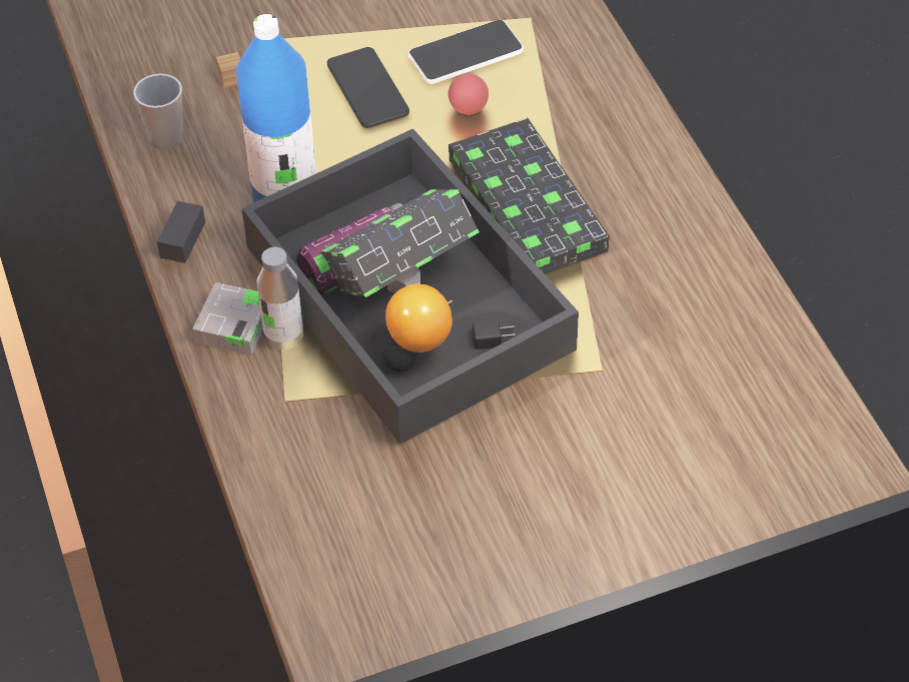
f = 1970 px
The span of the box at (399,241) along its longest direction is 0.18 metres.
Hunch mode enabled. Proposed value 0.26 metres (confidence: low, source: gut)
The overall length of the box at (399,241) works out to 0.18 metres.
